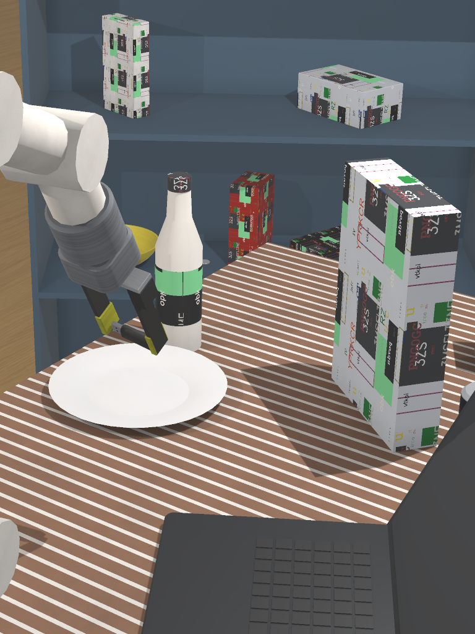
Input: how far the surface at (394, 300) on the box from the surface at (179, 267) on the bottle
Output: ~32 centimeters
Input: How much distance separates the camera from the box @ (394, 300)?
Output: ~141 centimeters
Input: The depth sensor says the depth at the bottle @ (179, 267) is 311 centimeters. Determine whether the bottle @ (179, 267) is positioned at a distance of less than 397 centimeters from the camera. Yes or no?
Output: yes
